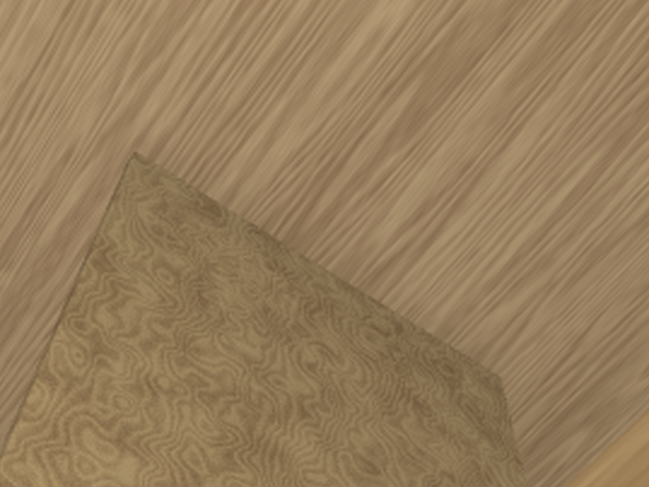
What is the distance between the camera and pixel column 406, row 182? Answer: ~44.4 inches
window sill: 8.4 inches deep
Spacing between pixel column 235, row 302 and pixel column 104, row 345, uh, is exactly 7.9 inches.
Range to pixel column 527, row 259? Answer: ~46.1 inches
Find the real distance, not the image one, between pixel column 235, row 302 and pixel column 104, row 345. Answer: 7.9 inches
